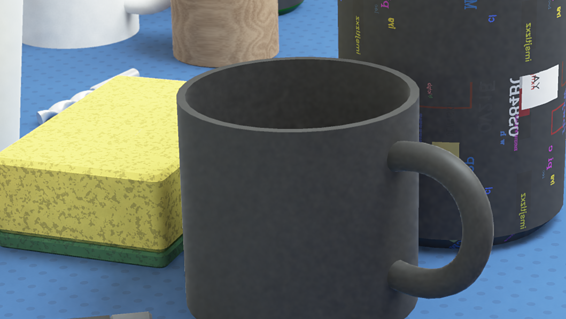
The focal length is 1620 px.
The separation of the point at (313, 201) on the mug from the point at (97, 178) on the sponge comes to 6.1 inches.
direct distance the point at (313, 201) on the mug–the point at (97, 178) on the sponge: 6.1 inches
